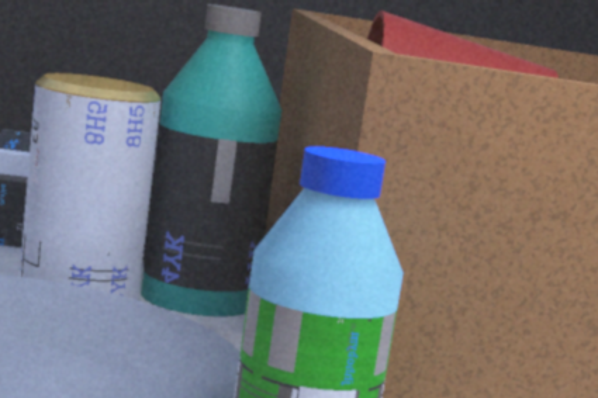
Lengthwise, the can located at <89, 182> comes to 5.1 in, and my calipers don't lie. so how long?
5.1 in
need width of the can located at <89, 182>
3 in
